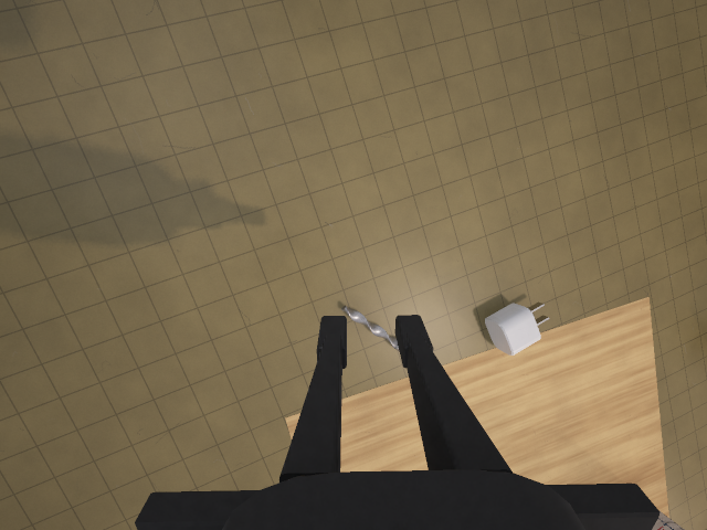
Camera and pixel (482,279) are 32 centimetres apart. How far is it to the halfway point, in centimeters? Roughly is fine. 16 centimetres
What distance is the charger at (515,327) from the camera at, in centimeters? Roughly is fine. 30 centimetres
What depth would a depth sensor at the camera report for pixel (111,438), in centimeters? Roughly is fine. 26 centimetres
